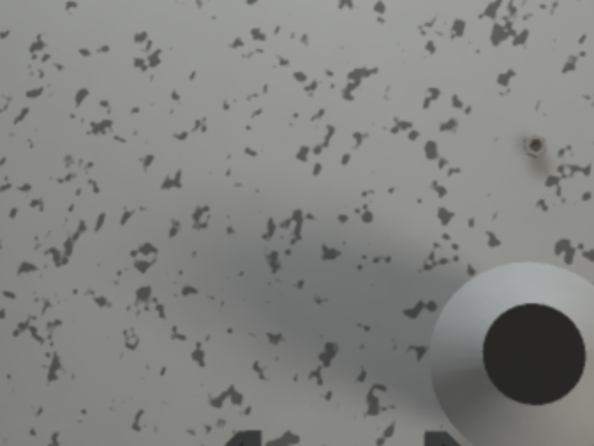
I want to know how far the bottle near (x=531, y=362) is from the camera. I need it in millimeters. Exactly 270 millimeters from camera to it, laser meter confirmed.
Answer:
270 millimeters.
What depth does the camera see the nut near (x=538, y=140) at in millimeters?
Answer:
441 millimeters.
